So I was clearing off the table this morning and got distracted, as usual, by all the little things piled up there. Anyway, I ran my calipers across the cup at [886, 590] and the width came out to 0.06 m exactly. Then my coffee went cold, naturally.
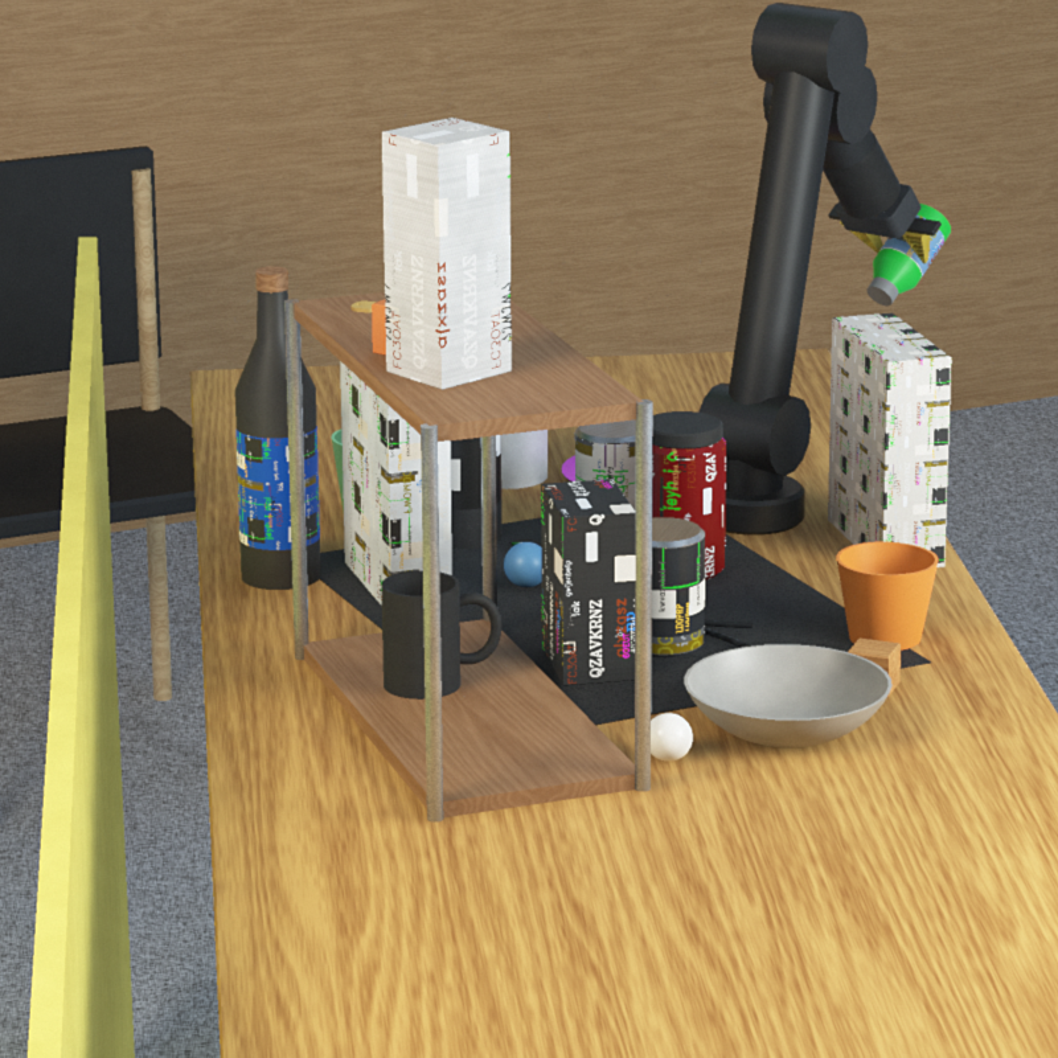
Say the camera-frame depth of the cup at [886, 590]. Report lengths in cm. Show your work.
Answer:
Real size = 6.0 cm, as given
Edges: (841, 587), (929, 599)
Size in pixels = √((929 − 841)² + (599 − 587)²) = 89 px
Focal length ≈ 3680 px
Distance from the camera = focal length × real size ÷ size in pixels = 3680 × 6.0 ÷ 89 = 248.1 cm
